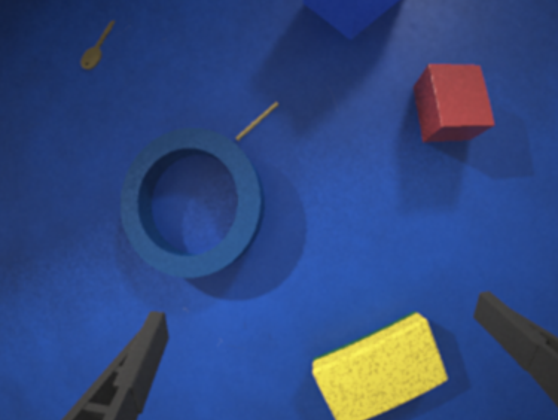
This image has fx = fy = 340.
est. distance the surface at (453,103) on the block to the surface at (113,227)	10.8 inches
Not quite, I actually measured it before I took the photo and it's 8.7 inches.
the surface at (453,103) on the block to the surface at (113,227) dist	8.7 inches
